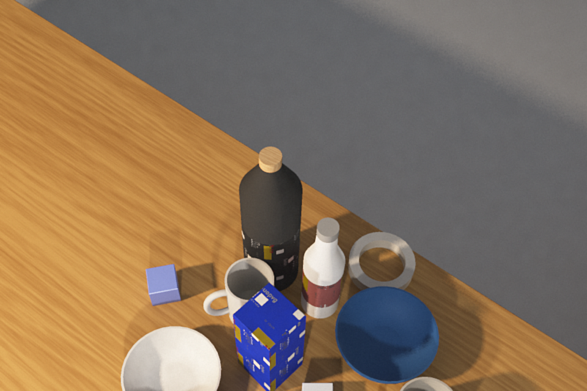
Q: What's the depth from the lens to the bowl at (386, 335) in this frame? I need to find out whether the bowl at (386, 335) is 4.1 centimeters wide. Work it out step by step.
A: Physical size ≈ 15.3 cm
Opposite edges: (350, 298), (423, 371)
Size in pixels = √((423 - 350)² + (371 - 298)²) = 103 px
Focal length ≈ 740 px
Depth = focal length × physical size / size in pixels = 740 × 15.3 / 103 = 109.9 cm
